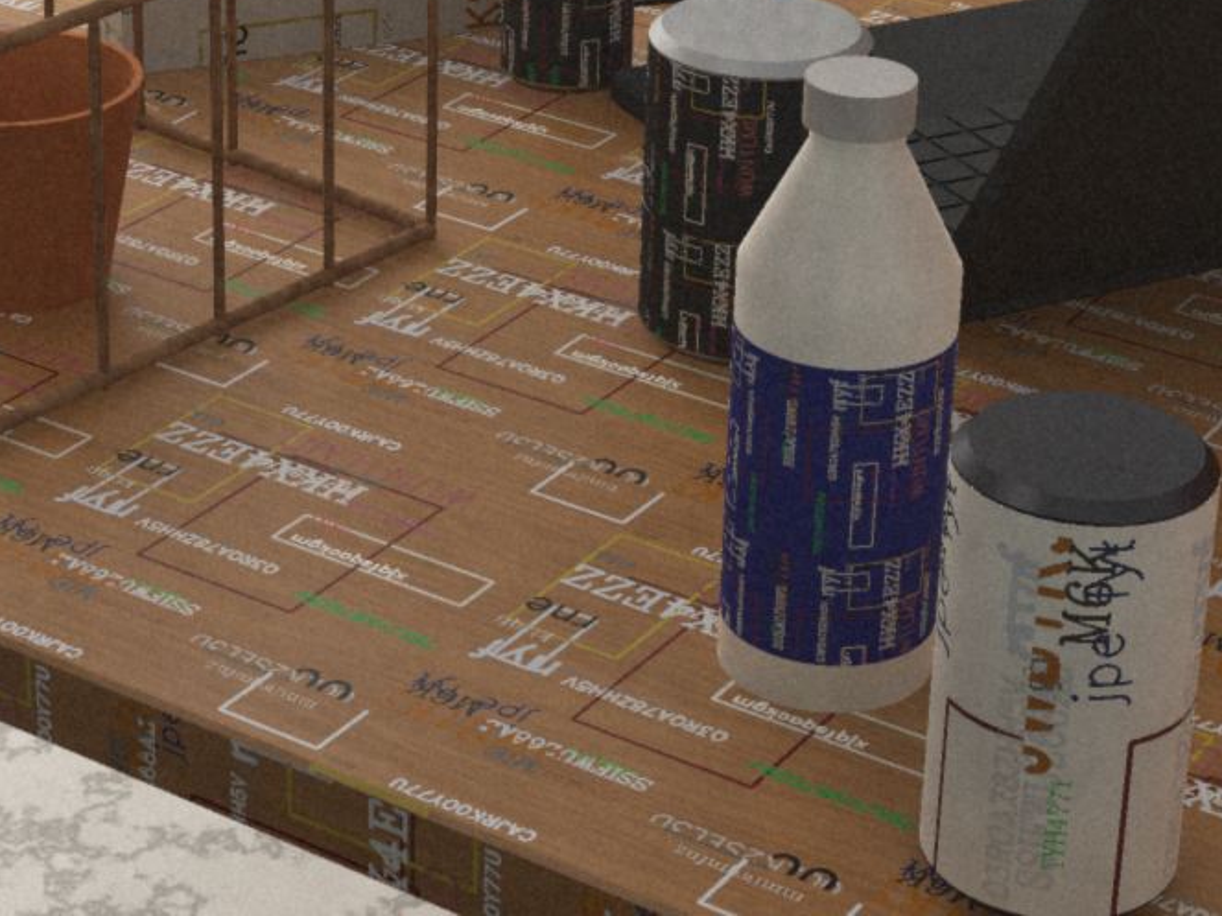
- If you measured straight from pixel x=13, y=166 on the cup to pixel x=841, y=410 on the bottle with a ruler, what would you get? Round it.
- The direct distance between pixel x=13, y=166 on the cup and pixel x=841, y=410 on the bottle works out to 35 centimetres.
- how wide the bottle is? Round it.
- The width of the bottle is 6 centimetres.
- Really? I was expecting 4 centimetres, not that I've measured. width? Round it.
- The true width of the bottle is 6 centimetres.
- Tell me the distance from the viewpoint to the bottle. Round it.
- The distance between the lens and the bottle is 93 centimetres.
